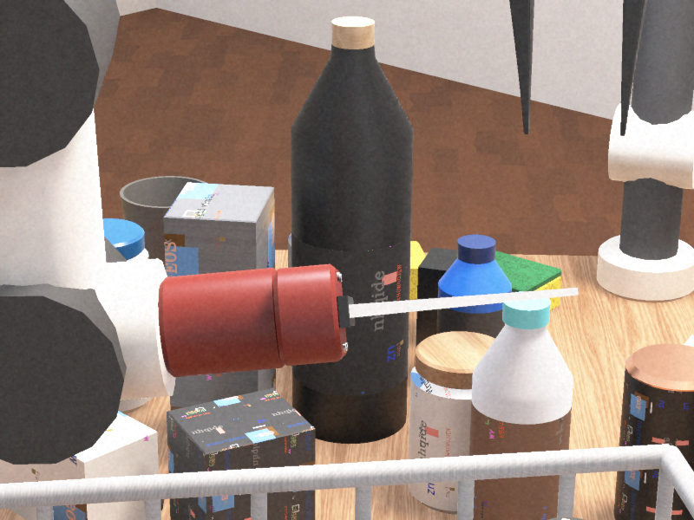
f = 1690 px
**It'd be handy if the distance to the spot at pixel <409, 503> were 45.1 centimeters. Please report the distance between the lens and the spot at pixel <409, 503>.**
117.9 centimeters

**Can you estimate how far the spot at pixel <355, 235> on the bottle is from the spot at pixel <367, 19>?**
15.2 centimeters

